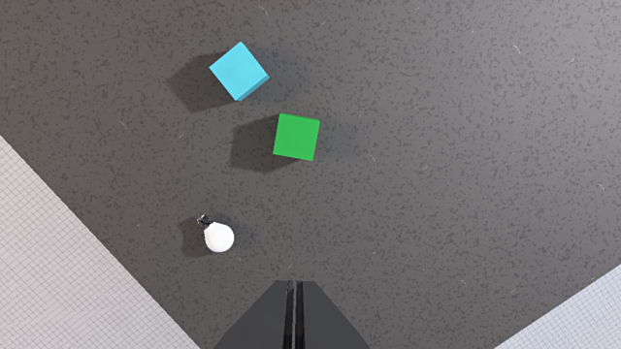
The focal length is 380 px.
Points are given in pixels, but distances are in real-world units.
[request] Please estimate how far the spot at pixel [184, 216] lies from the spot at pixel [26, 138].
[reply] approx 190 mm
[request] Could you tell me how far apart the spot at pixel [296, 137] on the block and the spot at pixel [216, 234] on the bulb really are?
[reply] It comes to 139 mm.
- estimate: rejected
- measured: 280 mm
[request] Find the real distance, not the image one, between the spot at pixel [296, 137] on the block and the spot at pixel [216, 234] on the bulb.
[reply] I get 280 mm.
